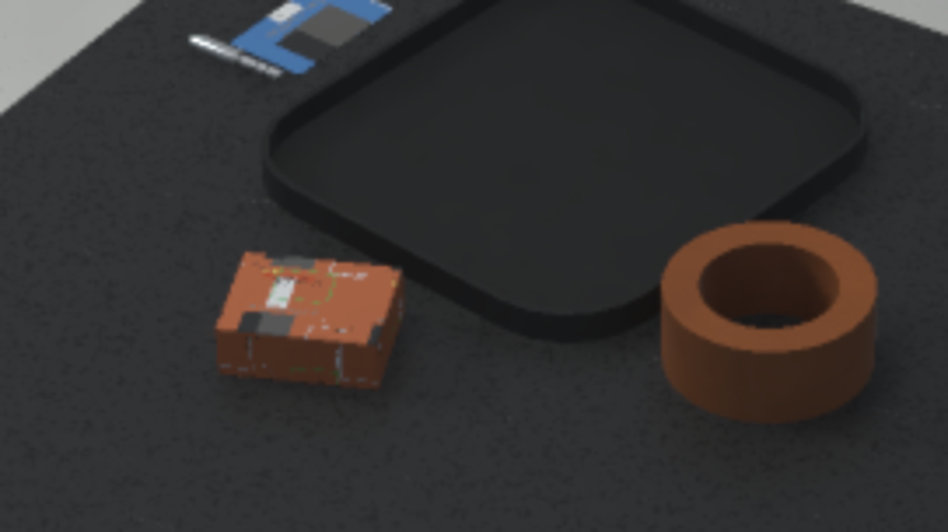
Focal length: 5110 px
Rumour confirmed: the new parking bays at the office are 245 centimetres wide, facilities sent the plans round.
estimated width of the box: 9 centimetres
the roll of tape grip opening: 11 centimetres
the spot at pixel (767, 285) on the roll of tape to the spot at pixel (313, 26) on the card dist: 38 centimetres
